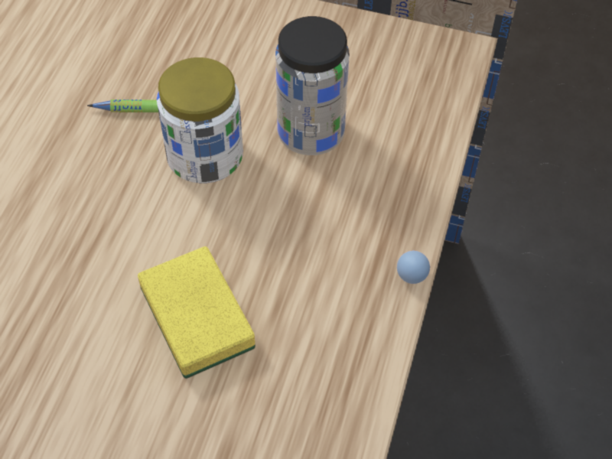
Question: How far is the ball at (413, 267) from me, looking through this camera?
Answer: Looks like 38 in.

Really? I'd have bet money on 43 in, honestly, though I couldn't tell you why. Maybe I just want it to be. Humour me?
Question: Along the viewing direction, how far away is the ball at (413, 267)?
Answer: Somewhere near 38 in.

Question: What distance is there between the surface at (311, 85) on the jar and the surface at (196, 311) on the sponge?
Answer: My estimate is 10 in.

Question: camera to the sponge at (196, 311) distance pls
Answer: Around 37 in.

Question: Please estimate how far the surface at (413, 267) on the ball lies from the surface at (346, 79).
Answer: They're about 8 in apart.

